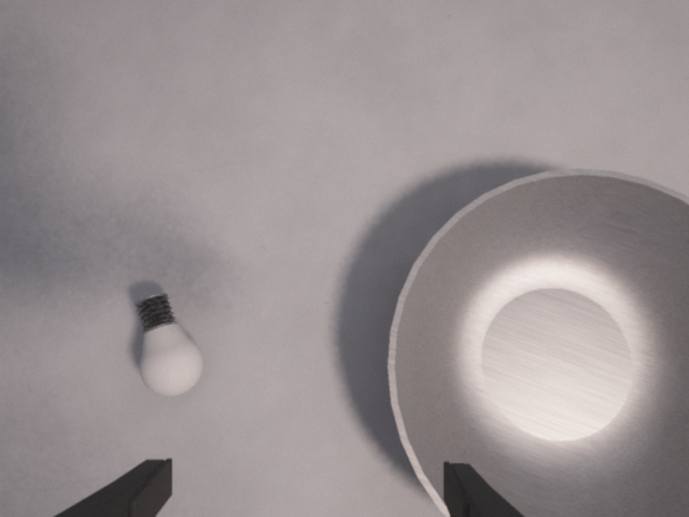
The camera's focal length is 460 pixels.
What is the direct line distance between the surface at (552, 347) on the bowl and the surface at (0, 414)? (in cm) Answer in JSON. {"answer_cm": 29.6}
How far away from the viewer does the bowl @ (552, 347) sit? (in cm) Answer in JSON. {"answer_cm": 24.5}
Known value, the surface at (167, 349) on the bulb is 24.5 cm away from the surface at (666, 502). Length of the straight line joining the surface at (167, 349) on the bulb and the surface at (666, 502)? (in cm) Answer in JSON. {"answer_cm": 24.5}
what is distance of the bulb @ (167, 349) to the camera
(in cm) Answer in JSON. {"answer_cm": 22.4}
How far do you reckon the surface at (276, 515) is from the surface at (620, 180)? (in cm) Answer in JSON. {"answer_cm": 23.6}
